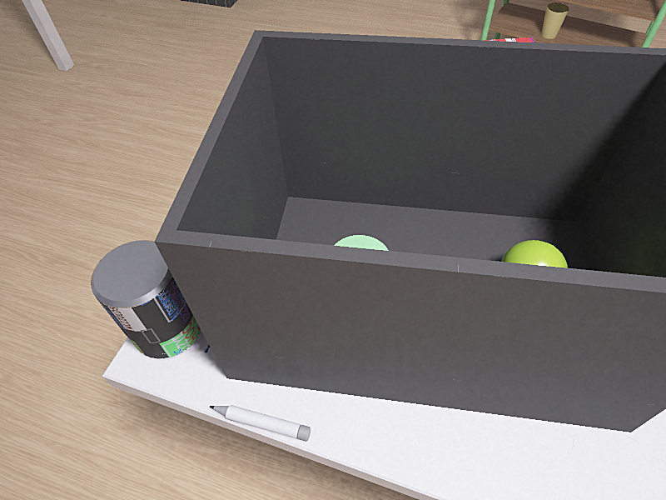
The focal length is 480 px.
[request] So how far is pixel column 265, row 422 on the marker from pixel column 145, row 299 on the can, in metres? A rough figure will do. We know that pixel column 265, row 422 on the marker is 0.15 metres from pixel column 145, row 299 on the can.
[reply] 0.15
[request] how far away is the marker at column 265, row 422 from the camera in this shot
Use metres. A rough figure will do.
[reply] 0.43
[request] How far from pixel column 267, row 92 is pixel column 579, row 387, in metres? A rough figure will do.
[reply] 0.38
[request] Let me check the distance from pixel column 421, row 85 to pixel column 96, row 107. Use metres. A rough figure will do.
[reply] 1.75
